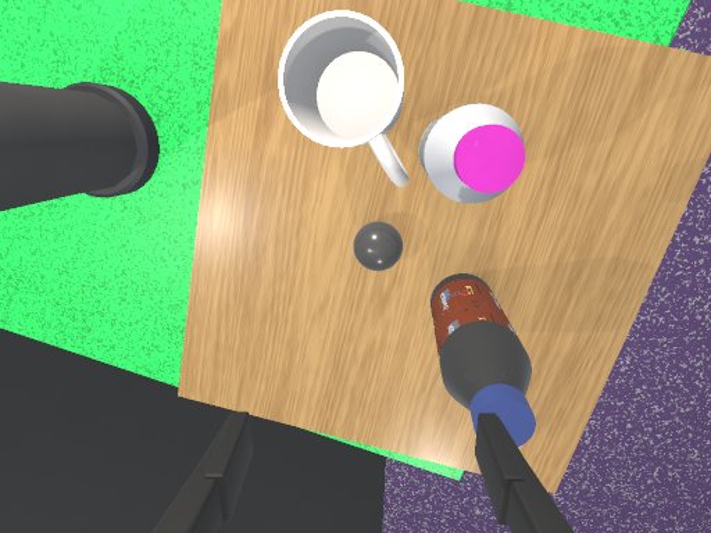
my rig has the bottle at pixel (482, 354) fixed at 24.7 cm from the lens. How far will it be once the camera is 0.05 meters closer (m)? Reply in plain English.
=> It works out to 0.197 meters.
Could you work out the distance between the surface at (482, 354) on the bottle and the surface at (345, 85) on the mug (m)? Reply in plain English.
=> As the crow flies, the surface at (482, 354) on the bottle to the surface at (345, 85) on the mug is 0.222 meters.
